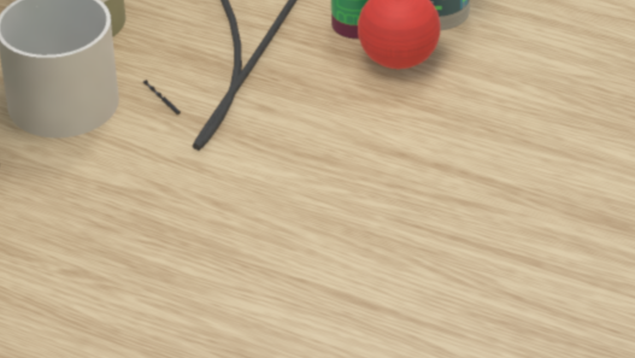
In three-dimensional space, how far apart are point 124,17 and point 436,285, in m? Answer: Close to 0.4 m.
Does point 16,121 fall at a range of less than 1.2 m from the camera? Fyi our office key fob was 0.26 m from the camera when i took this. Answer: no
